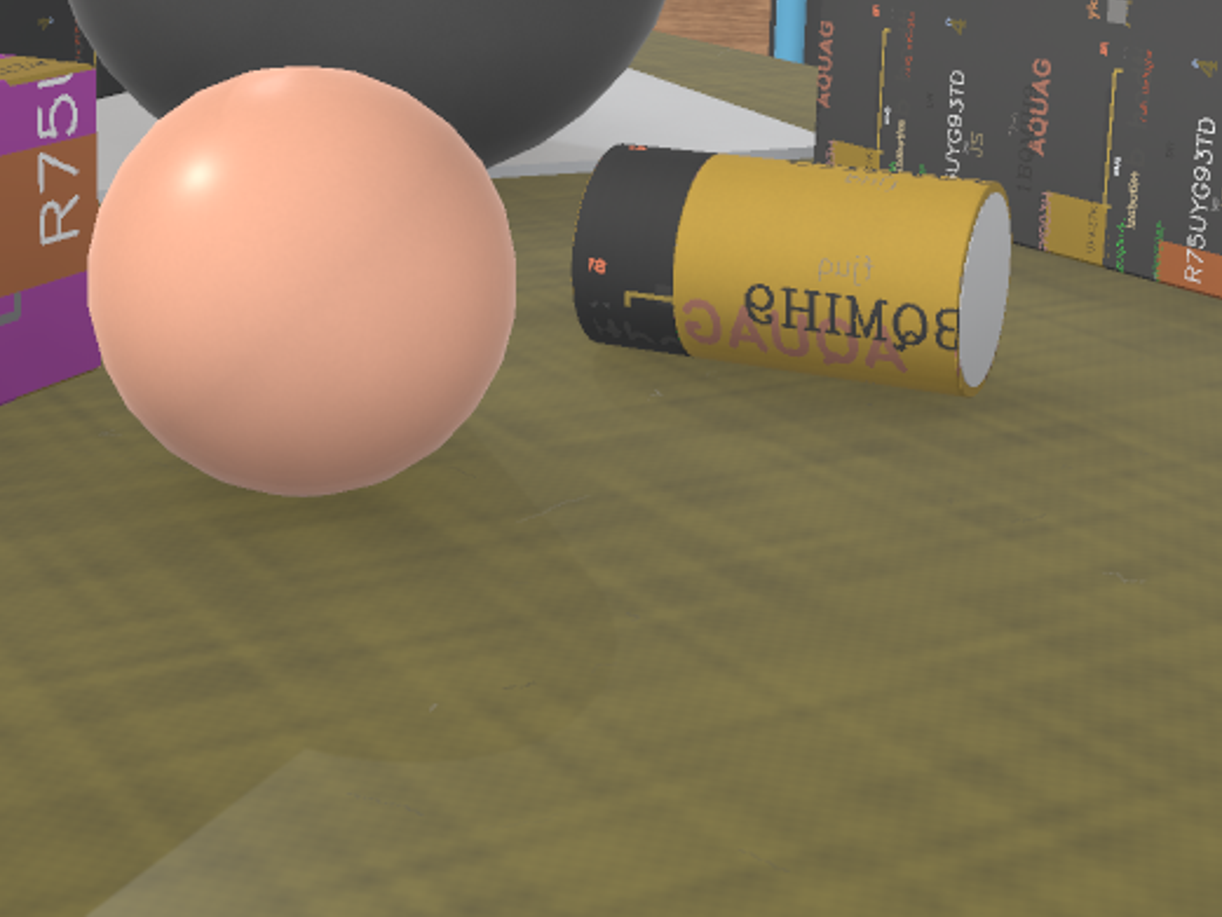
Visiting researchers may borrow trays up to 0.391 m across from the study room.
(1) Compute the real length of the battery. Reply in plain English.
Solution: About 0.067 m.
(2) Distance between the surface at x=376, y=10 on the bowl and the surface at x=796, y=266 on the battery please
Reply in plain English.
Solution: Somewhere around 0.126 m.
